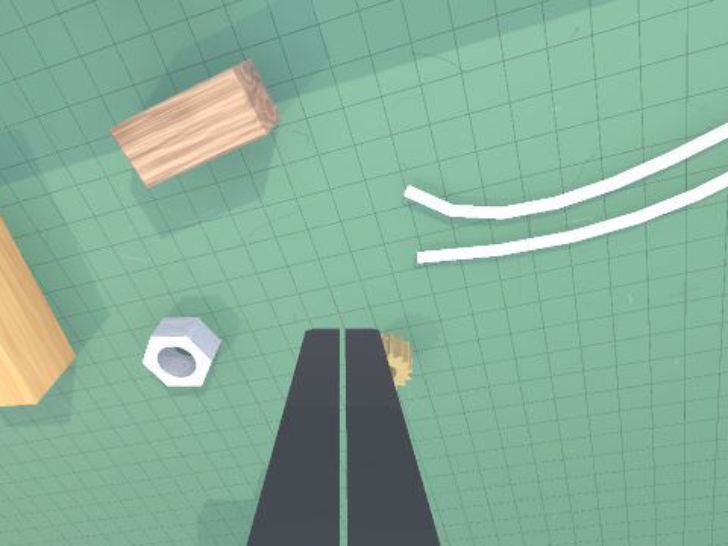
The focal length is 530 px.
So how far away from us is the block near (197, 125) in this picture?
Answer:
9.1 inches
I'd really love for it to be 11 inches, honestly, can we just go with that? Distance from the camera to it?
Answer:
9.1 inches
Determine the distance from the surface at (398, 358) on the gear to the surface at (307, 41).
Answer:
6.9 inches
